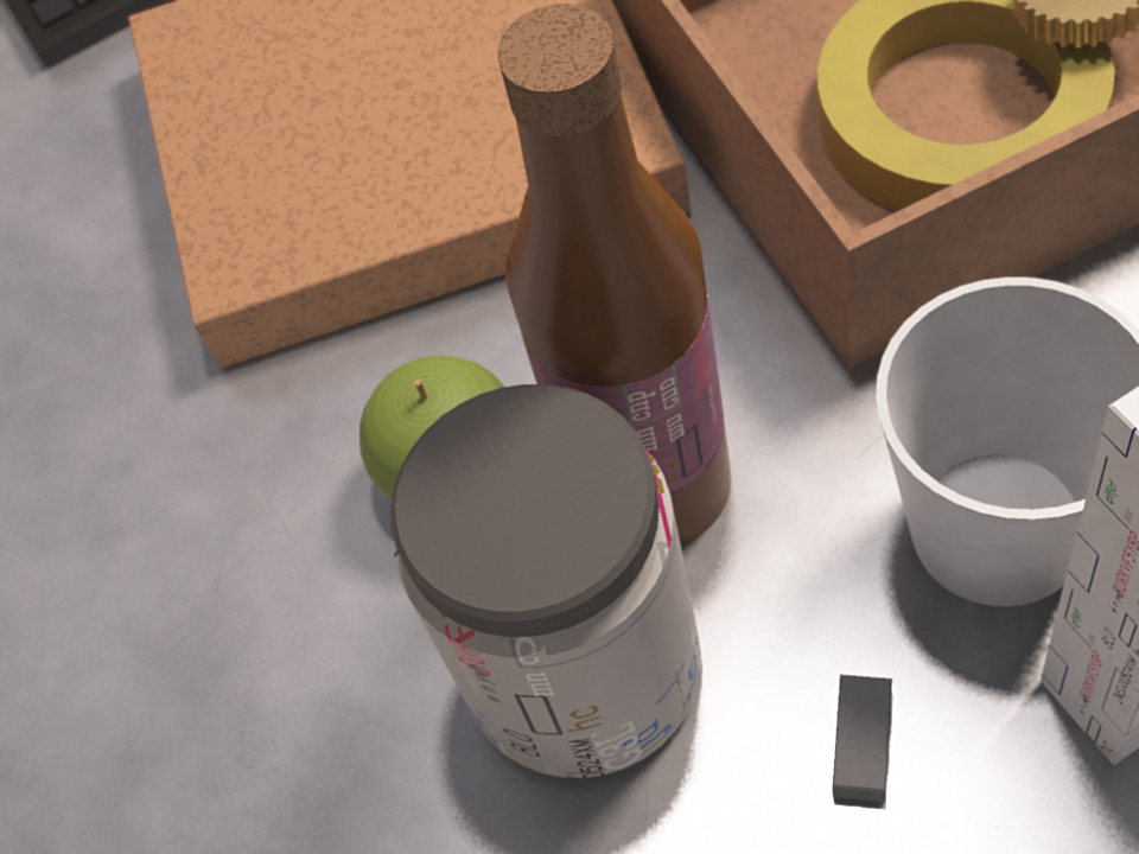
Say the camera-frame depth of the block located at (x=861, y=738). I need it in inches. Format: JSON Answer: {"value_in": 21.4}
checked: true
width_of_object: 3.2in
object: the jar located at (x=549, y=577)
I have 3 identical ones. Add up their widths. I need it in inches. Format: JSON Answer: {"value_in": 9.6}
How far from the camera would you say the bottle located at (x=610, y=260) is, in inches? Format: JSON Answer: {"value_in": 18.7}
